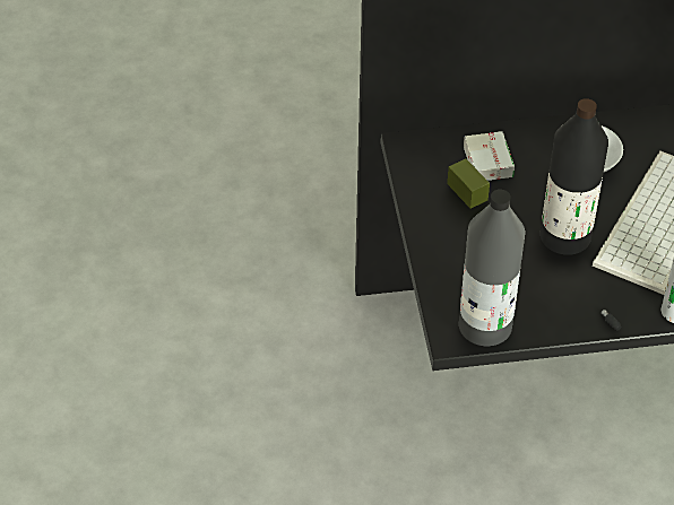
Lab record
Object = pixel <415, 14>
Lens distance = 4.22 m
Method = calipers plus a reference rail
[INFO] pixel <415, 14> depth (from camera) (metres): 4.22
